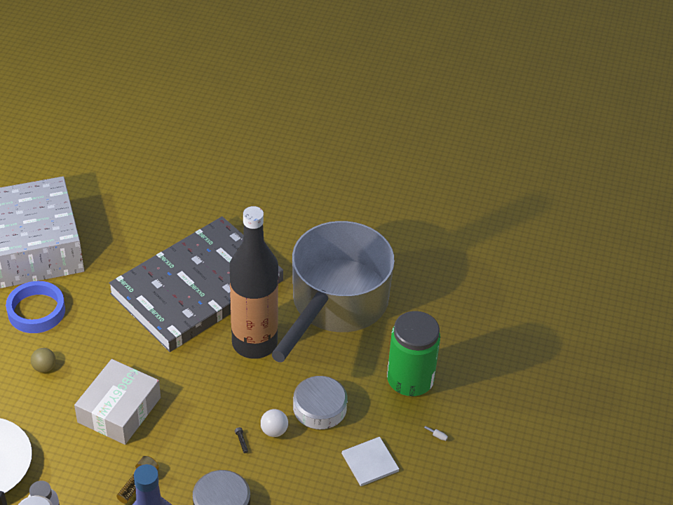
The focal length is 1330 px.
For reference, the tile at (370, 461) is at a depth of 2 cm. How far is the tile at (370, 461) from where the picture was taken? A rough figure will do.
That 2 cm doesn't fit this picture. I'd estimate 2m.
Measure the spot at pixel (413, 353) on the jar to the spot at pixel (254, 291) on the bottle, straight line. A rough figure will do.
0.3m
